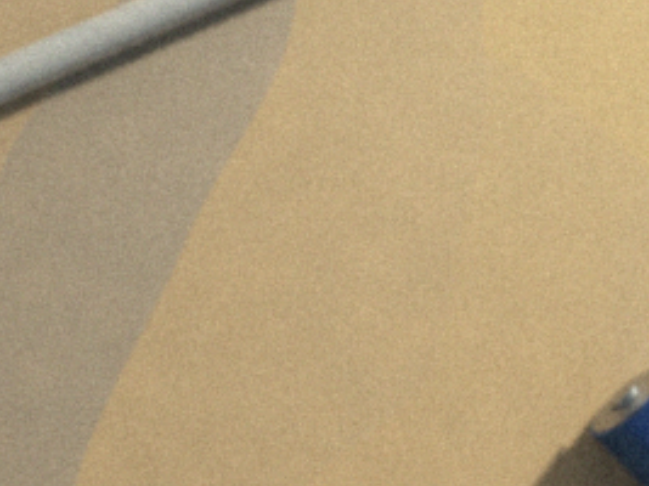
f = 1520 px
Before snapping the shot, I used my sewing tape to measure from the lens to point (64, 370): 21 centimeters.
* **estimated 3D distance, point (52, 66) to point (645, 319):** 10.1 centimeters.
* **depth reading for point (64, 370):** 21 centimeters.
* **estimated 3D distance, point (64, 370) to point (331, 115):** 5.8 centimeters.
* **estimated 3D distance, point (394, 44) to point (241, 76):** 2.7 centimeters.
